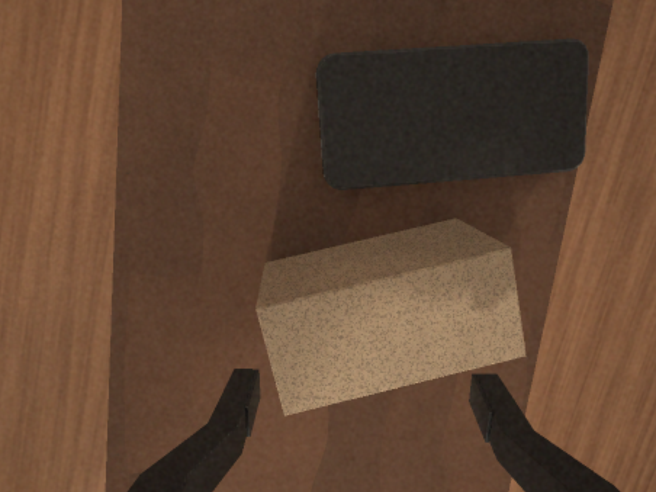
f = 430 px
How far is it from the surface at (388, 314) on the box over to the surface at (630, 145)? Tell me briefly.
Close to 18.8cm.

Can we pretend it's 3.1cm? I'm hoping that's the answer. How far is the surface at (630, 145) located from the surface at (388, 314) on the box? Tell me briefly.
approx 18.8cm

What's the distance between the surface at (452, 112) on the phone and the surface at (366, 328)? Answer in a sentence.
My estimate is 12.6cm.

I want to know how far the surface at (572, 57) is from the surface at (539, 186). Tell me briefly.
Around 7.3cm.

